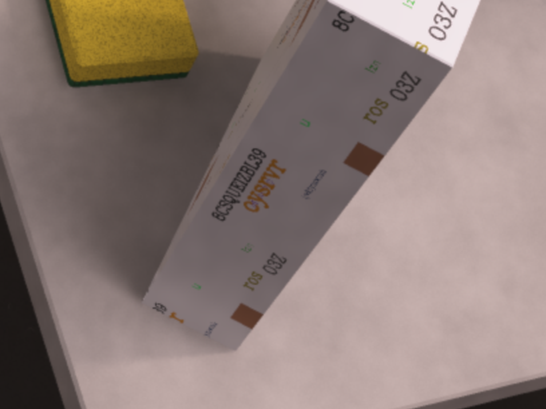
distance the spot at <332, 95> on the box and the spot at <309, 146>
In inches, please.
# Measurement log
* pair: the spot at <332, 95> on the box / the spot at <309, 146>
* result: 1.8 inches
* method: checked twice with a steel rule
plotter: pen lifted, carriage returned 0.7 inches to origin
1.8
